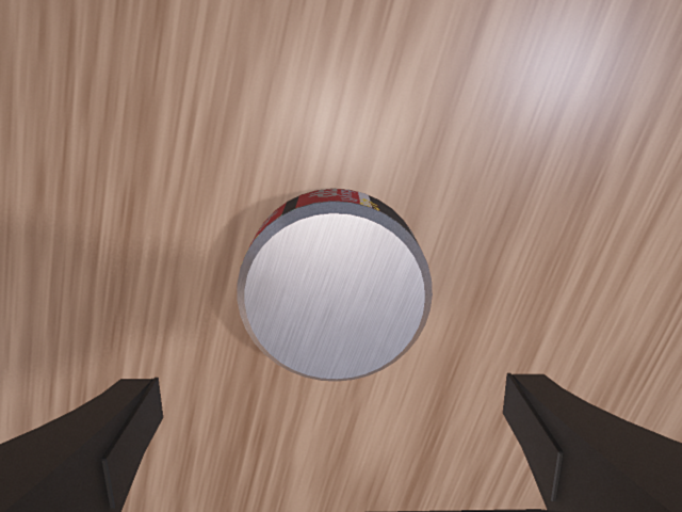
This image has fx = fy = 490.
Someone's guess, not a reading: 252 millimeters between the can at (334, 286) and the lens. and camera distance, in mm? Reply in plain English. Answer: In camera coordinates, the can at (334, 286) has a depth of 207 millimeters.
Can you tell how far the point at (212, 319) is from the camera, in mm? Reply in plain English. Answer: The camera depth at the point at (212, 319) is 250 millimeters.
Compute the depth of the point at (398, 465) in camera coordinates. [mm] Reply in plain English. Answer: Measured from the camera, the point at (398, 465) is 282 millimeters away.
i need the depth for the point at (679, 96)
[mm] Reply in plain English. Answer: The point at (679, 96) has a depth from the camera of 217 millimeters.
